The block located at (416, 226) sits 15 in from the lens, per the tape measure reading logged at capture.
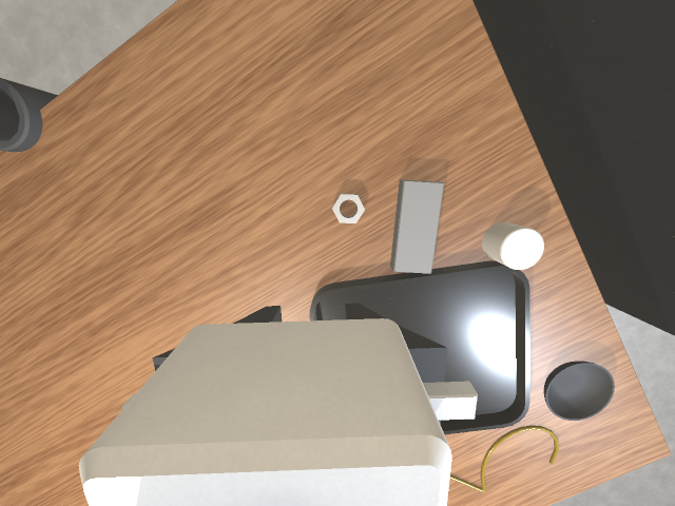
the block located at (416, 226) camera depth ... 15 in
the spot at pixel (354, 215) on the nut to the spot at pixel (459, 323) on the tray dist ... 9 in
